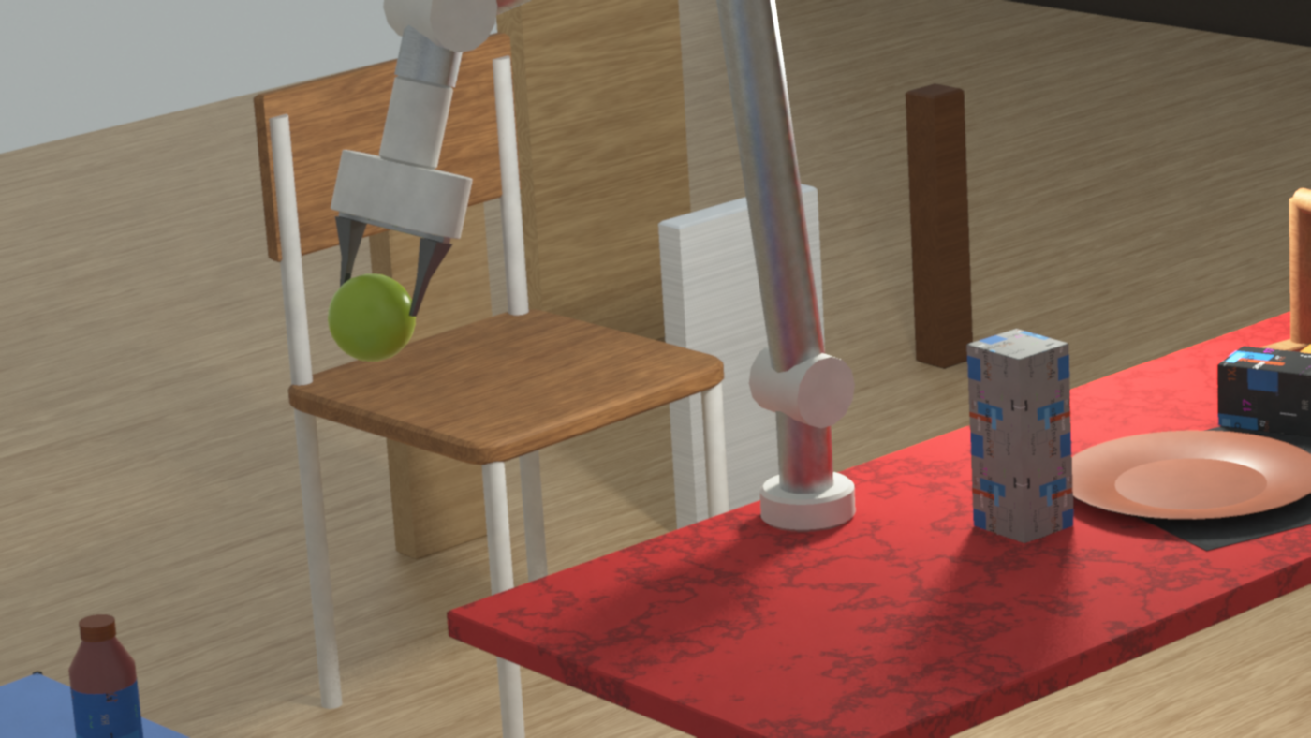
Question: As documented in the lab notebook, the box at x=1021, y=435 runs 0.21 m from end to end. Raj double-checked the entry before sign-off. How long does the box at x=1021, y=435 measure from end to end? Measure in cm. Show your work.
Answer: Real span = 21.0 cm, as given
There's nothing to calculate: the length is 21.0 cm.
